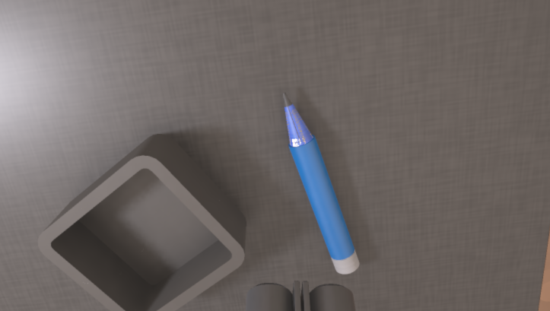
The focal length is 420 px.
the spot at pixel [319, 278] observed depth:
327 mm
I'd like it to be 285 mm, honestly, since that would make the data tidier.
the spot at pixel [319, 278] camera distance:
327 mm
